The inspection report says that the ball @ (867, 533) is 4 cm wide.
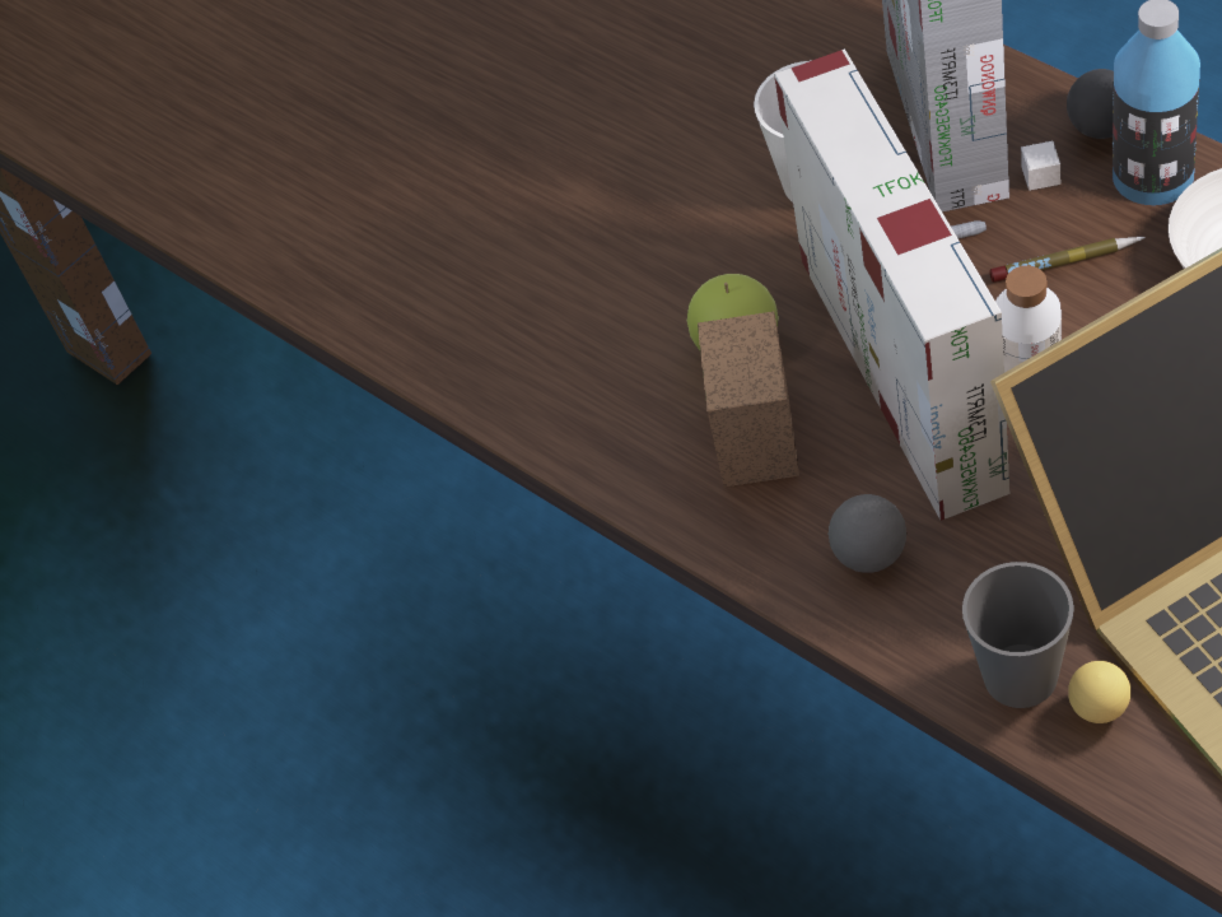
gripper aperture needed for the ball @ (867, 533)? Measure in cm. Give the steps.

Actual span: about 4.0 cm (as stated)
No estimate is needed, so the answer is 4.0 cm.
